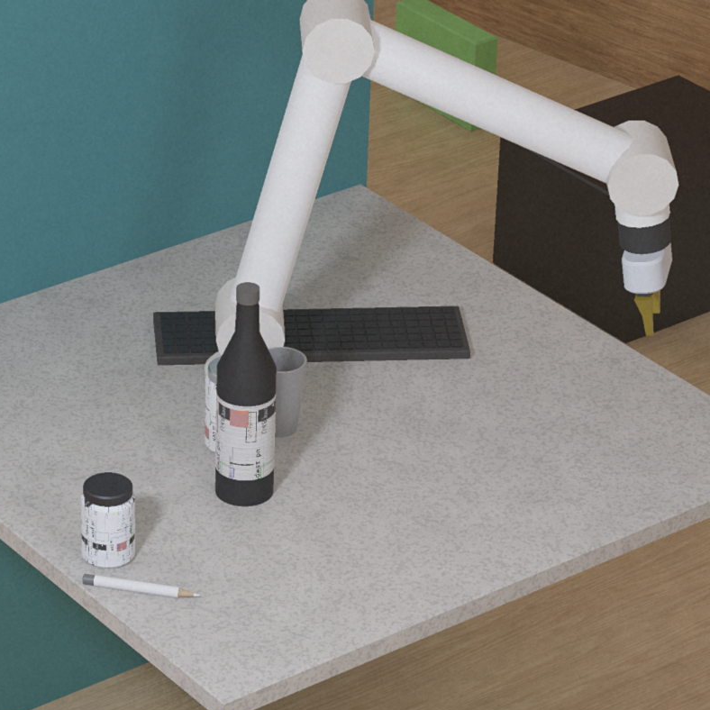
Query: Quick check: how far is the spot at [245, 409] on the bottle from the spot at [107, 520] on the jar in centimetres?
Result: 24 cm
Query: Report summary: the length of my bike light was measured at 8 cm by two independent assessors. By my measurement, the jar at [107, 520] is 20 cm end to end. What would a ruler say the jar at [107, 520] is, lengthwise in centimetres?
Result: 20 cm
